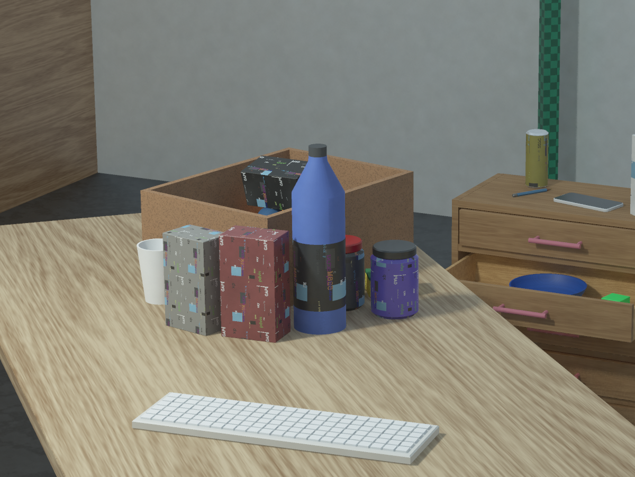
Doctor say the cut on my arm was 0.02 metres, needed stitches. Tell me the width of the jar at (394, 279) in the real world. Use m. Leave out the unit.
0.08
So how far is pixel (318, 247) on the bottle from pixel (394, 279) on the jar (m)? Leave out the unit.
0.16
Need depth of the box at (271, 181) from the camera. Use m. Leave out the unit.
4.02
